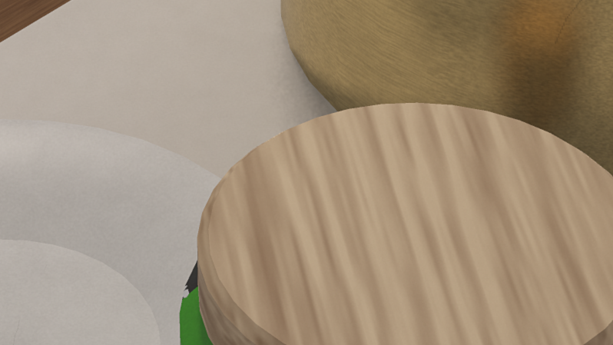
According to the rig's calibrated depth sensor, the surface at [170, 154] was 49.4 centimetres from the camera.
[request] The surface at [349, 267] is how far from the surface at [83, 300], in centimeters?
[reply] about 15.4 centimetres
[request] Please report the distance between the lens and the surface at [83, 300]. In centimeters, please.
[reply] about 47.3 centimetres
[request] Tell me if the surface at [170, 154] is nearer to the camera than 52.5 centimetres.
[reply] yes
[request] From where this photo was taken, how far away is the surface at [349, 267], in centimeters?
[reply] about 33 centimetres
